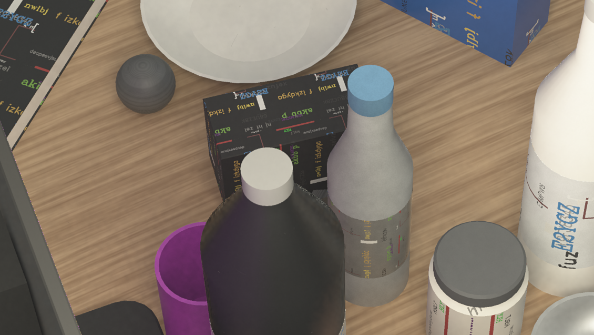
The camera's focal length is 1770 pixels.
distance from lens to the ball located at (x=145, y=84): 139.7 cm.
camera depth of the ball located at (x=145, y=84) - 139.7 cm
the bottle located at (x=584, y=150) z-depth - 117.2 cm
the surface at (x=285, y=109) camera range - 133.6 cm
